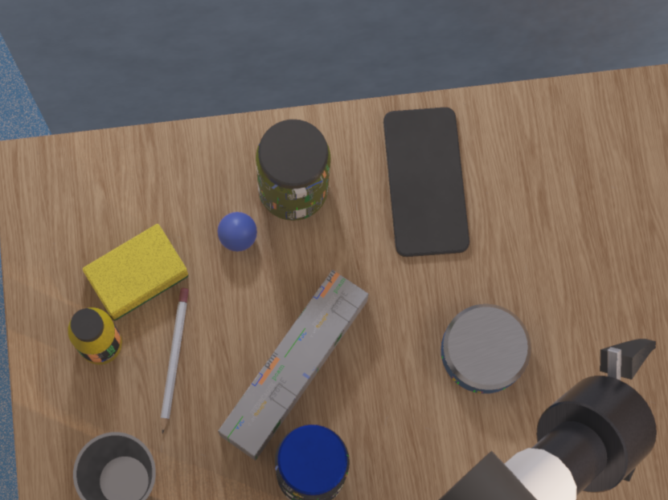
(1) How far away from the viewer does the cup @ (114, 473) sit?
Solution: 1384 mm.
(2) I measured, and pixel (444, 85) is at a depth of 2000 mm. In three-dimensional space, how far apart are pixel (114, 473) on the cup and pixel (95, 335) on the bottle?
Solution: 149 mm.
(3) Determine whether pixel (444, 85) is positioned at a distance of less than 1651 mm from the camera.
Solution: Nope.
